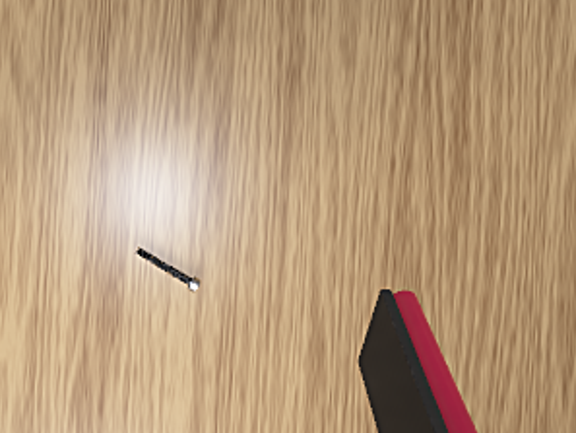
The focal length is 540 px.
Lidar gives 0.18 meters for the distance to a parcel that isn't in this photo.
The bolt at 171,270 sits 0.17 meters from the camera.
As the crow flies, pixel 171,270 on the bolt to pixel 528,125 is 0.13 meters.
